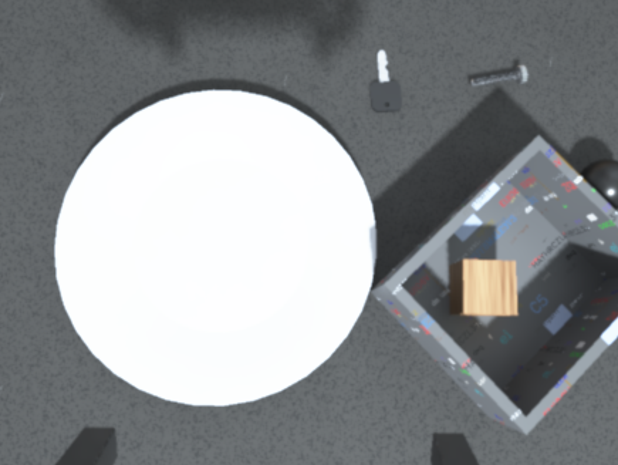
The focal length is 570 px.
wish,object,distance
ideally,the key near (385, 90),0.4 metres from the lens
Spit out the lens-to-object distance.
I'd say 0.45 metres.
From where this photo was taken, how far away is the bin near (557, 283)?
Roughly 0.42 metres from the viewpoint.
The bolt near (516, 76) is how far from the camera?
Looks like 0.44 metres.
